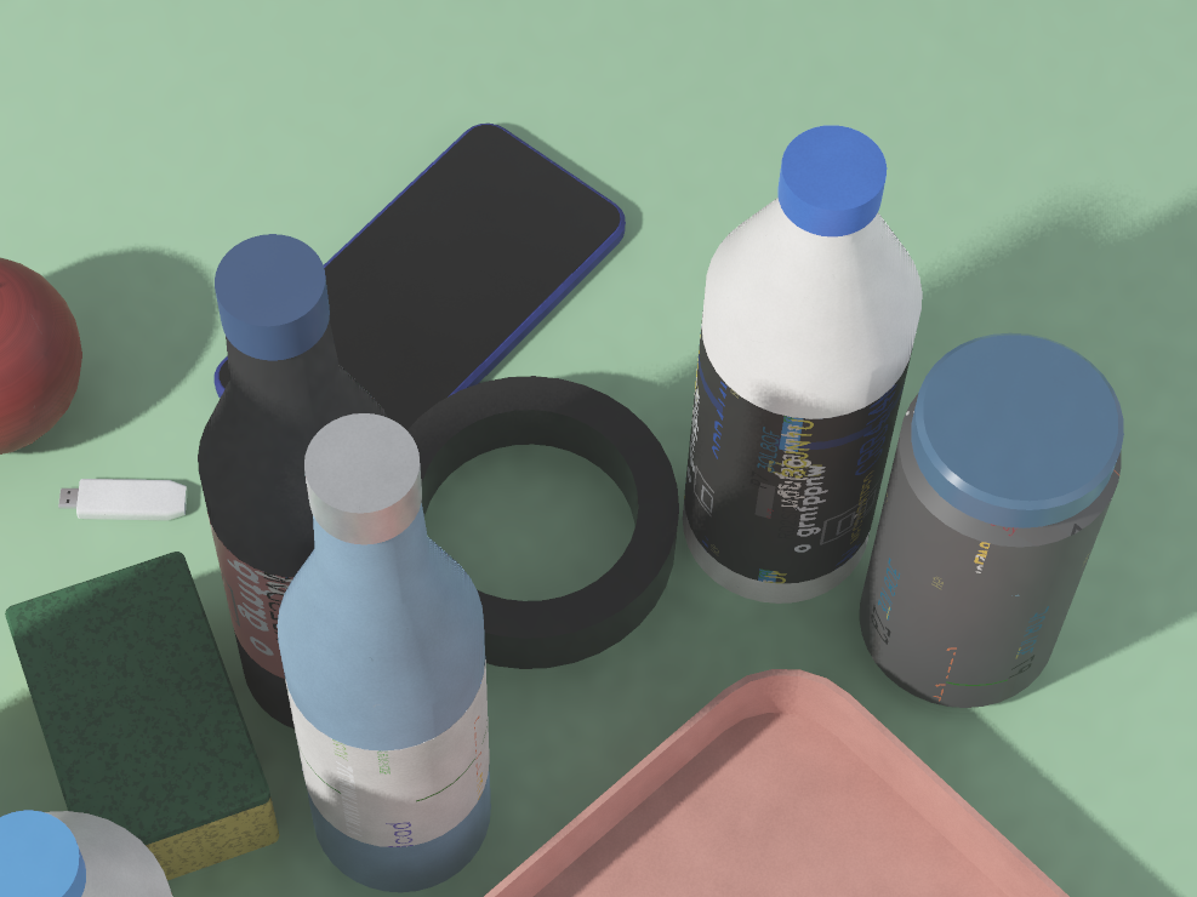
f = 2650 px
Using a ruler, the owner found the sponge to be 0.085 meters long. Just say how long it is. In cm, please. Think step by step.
Actual span = 8.5 cm (as stated)
There's nothing to calculate: the length is 8.5 cm.
